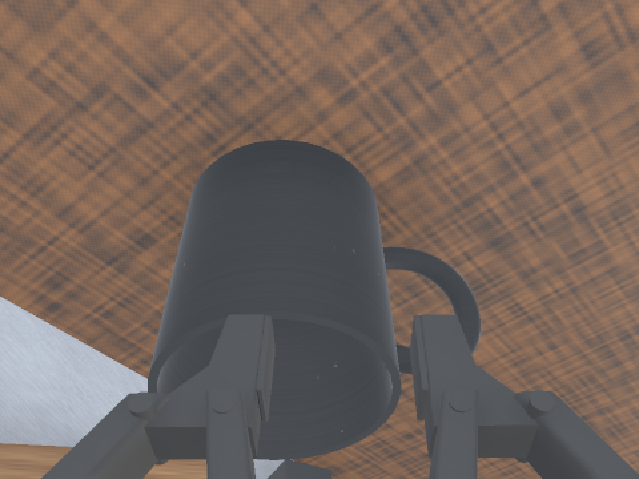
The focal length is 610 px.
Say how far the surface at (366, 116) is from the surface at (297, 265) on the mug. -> Approximately 7.8 cm.
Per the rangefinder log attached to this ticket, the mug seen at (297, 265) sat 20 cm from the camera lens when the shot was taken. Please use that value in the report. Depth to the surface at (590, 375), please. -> It's 36.9 cm away.
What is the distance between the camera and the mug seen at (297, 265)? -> Depth: 20 cm.
